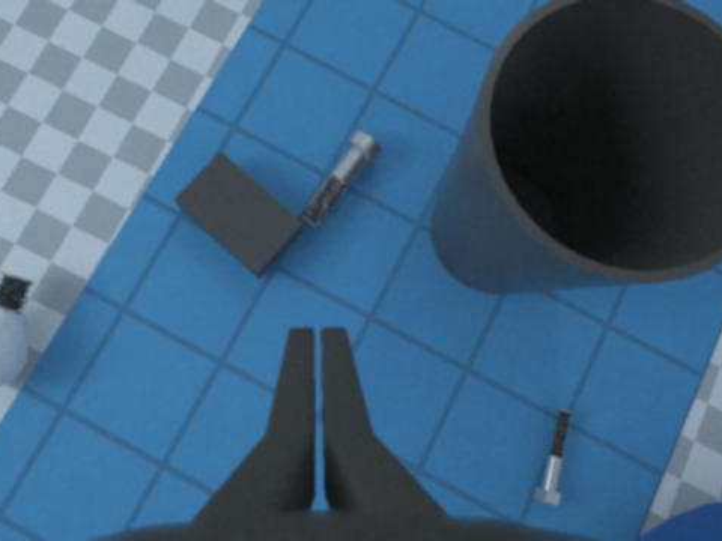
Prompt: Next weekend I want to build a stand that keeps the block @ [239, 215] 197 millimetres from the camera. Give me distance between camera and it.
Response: 246 millimetres.

